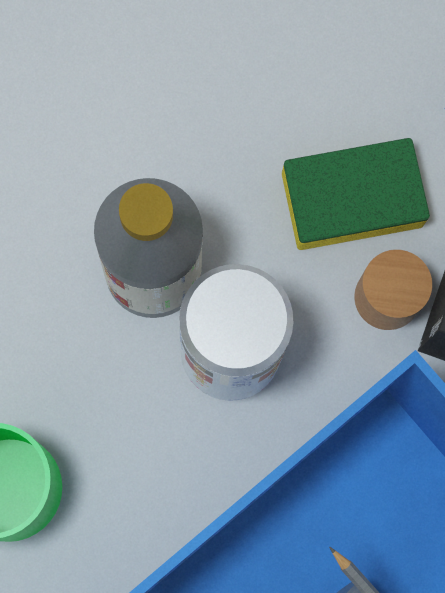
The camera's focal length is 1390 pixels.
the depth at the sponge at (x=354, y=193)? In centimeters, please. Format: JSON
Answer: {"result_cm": 91.3}
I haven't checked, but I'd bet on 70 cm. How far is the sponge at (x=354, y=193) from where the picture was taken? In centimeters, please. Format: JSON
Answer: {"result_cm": 91.3}
